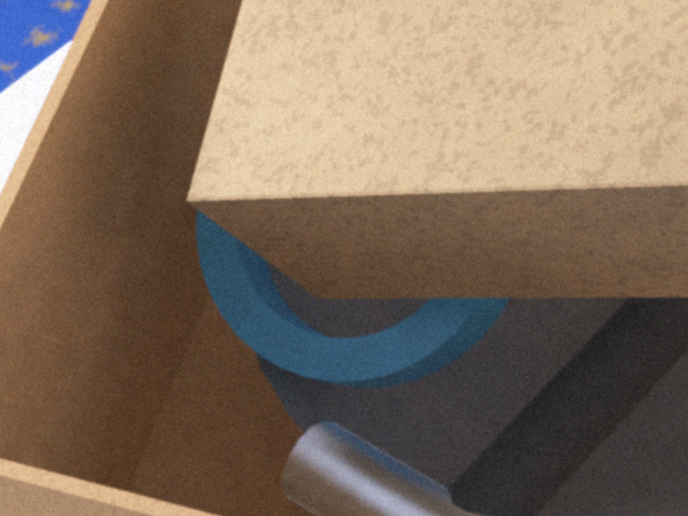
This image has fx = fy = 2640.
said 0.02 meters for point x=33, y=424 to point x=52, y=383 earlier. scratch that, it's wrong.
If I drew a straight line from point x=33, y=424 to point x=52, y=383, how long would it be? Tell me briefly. Just about 0.016 meters.
